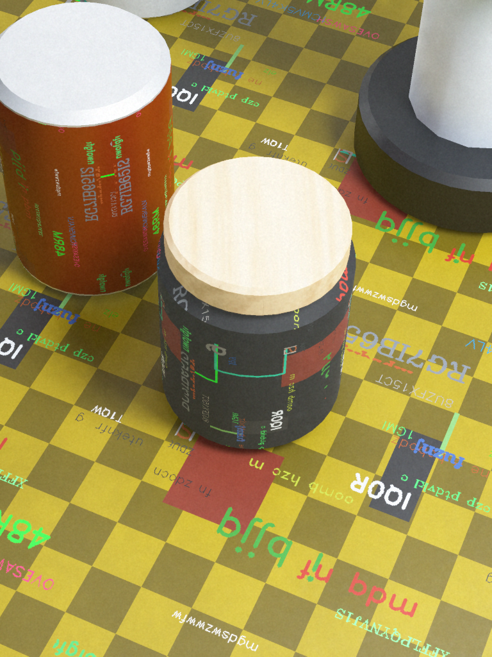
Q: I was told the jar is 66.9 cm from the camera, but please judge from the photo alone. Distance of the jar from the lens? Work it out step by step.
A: Physical span: about 7.3 cm
Endpoints: (159, 307), (351, 298)
Apparent span = sqrt((351 - 159)^2 + (307 - 298)^2) = 192 px
Focal length: about 1320 px
Depth = focal length * physical span / apparent span = 1320 * 7.3 / 192 = 50.2 cm
